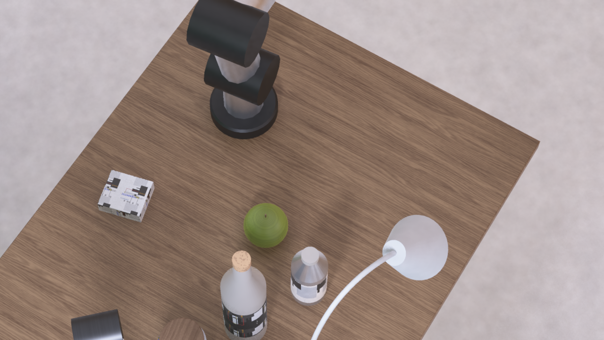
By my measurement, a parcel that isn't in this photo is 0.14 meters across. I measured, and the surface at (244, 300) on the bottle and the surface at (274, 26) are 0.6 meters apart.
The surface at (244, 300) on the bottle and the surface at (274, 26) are 0.6 meters apart.
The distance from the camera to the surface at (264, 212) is 2.2 meters.
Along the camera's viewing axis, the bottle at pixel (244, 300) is 2 meters out.
